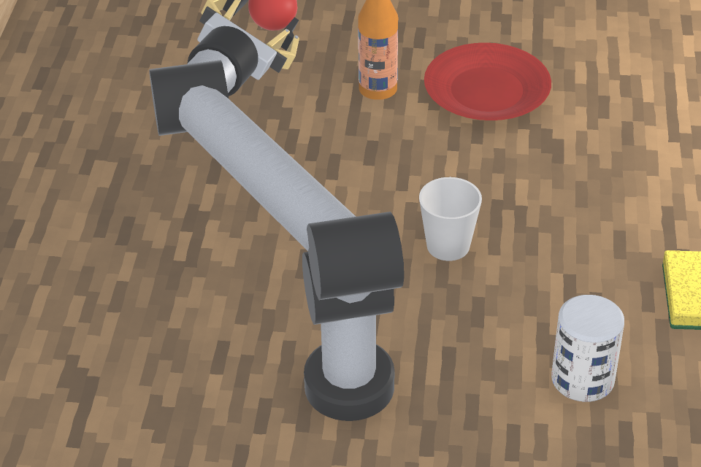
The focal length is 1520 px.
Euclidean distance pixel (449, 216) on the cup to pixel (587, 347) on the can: 1.1 feet
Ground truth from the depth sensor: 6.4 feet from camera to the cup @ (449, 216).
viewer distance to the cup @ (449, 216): 6.4 feet
